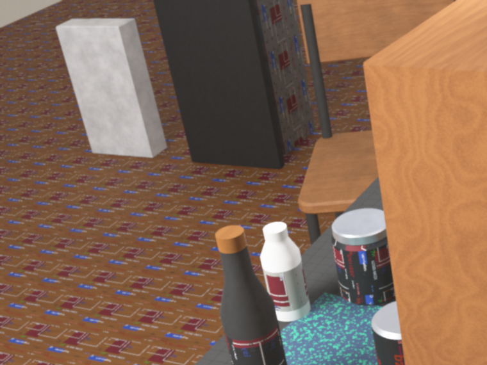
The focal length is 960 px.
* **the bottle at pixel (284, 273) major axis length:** 0.13m
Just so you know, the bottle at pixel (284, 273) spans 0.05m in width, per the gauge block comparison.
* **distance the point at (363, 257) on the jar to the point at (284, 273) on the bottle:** 0.1m
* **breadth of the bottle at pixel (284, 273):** 0.05m
